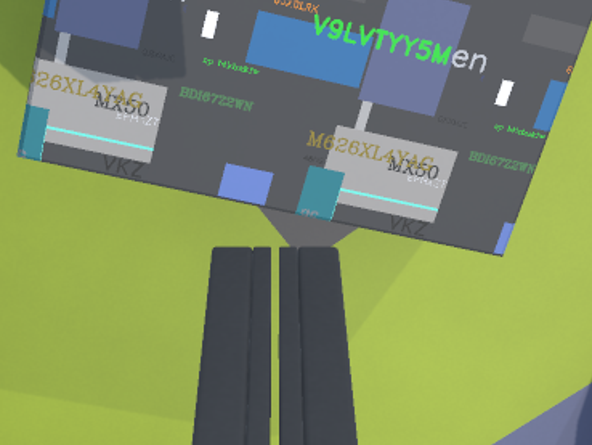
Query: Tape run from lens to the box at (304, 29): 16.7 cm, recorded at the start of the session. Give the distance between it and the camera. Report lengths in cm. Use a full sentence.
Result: Along the camera's viewing axis, the box at (304, 29) is 16.7 cm out.
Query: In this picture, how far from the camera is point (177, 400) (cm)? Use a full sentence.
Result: The camera depth at point (177, 400) is 23 cm.
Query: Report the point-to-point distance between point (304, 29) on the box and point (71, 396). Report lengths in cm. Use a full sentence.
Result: From point (304, 29) on the box to point (71, 396) it is 10.4 cm.
